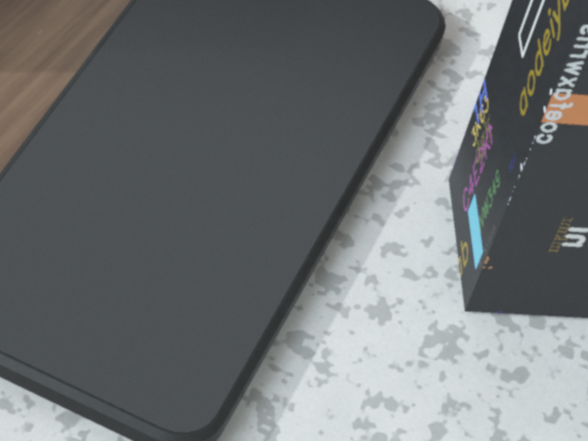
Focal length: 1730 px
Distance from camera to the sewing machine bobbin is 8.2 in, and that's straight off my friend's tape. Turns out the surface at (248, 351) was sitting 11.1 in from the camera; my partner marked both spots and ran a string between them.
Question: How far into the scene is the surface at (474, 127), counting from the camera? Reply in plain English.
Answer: 11.9 in.

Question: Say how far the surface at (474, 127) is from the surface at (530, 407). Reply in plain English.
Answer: Straight line: 1.9 in.

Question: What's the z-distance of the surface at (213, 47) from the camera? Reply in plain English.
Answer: The depth is 12.7 in.

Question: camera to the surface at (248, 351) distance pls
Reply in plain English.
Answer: The camera is 11.1 in from the surface at (248, 351).

